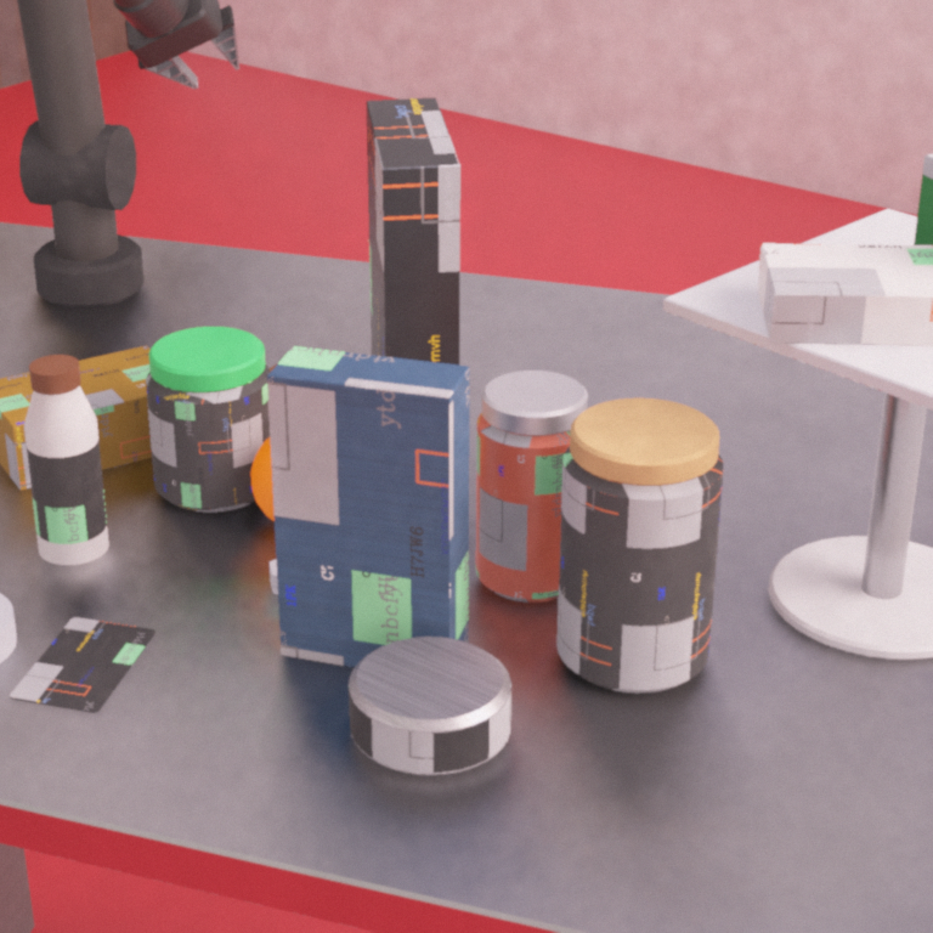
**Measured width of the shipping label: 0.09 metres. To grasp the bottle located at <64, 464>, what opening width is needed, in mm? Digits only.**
44

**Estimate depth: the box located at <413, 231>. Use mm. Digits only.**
1175

